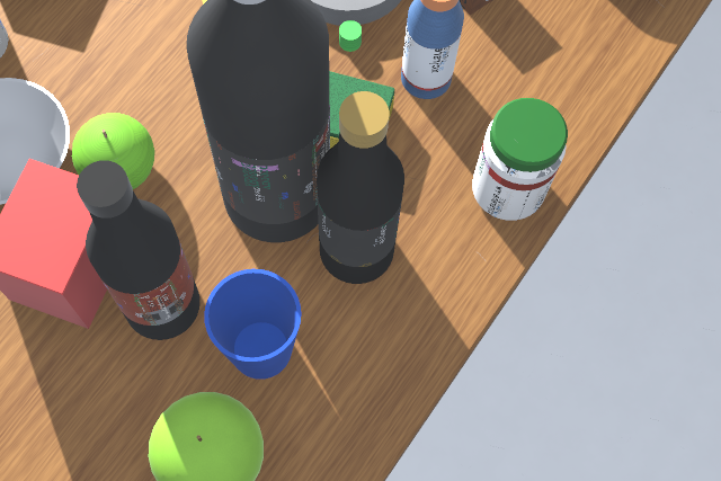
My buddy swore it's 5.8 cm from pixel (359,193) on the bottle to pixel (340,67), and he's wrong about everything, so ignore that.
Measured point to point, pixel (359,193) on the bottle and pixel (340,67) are 24.8 cm apart.
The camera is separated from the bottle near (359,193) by 69.8 cm.
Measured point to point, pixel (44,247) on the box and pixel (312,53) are 25.9 cm apart.
